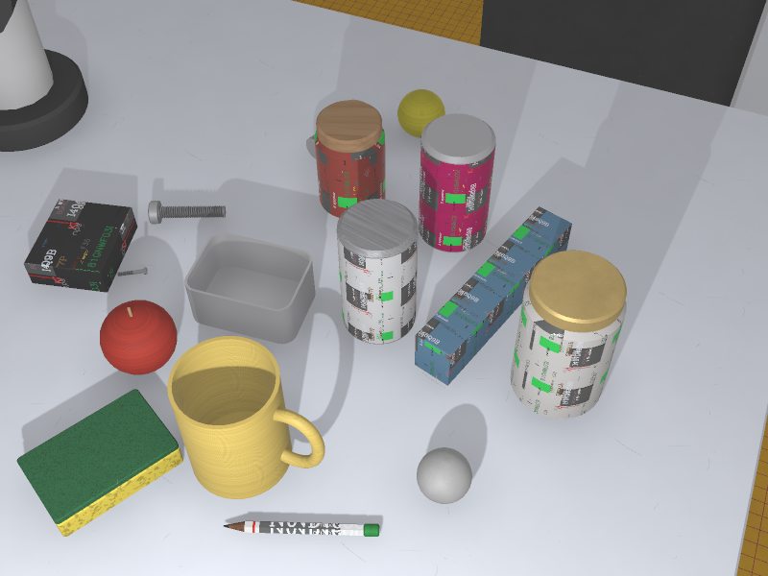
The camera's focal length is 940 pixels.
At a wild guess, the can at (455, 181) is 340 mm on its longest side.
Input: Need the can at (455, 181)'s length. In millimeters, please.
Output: 132 mm
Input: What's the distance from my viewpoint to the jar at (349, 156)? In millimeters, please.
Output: 859 mm
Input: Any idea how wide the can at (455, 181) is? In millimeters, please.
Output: 64 mm
